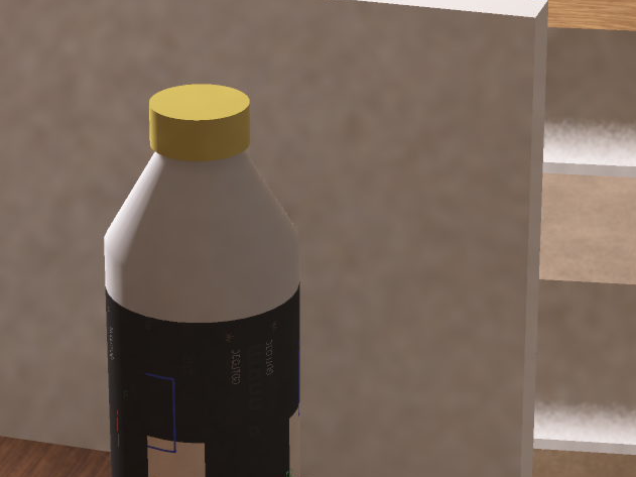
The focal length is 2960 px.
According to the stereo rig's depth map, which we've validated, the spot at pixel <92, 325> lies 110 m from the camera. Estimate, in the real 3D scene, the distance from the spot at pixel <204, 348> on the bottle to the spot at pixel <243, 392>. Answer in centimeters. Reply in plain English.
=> Approximately 2 cm.
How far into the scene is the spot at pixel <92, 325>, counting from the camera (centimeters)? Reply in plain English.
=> About 110.7 cm, going by the photo. Is 110 m a typo?
